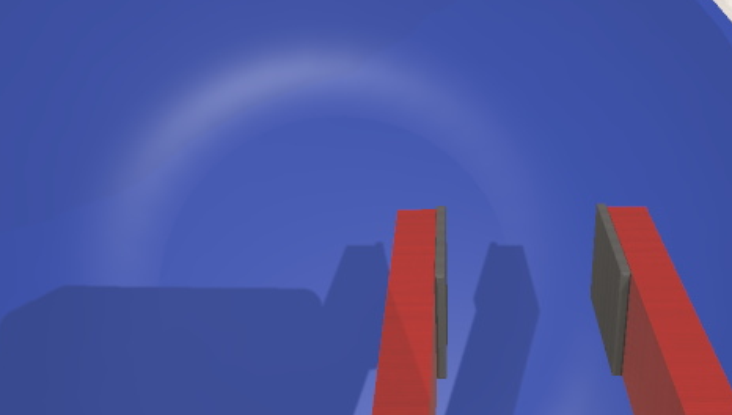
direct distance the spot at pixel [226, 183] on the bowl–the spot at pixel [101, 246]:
1.1 inches.
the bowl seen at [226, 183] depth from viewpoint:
7 inches.
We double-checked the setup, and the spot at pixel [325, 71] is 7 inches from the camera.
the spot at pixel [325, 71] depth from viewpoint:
7 inches.
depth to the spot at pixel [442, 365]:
4.3 inches.
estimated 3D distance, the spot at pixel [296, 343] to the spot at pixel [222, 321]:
0.6 inches.
